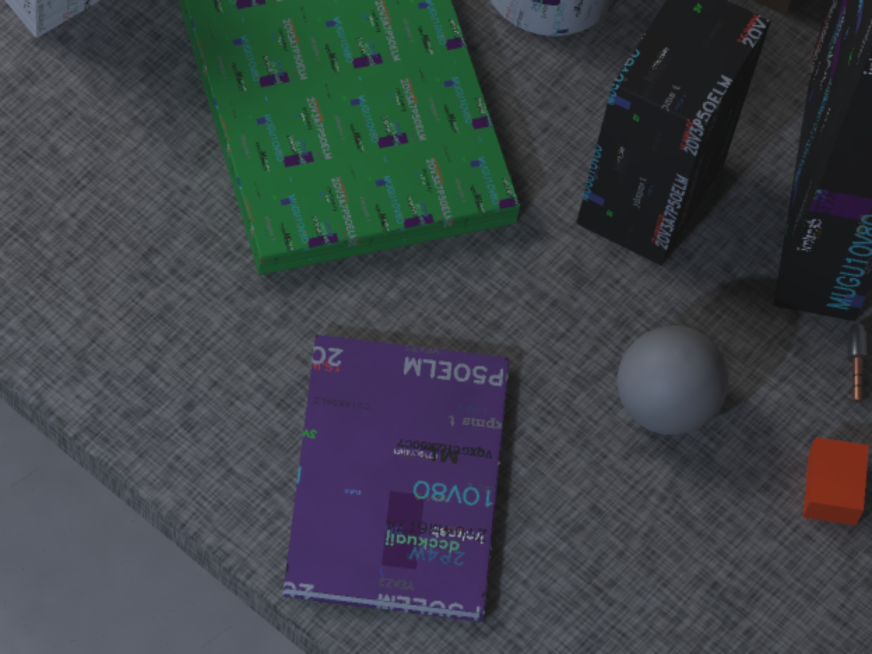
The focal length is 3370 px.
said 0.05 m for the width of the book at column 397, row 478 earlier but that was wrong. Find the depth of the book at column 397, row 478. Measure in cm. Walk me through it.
Physical size ≈ 12.0 cm
Endpoints: (300, 465), (495, 489)
Size in pixels = √((495 − 300)² + (489 − 465)²) = 196 px
Depth = focal length × physical size / size in pixels = 3370 × 12.0 / 196 = 206.3 cm
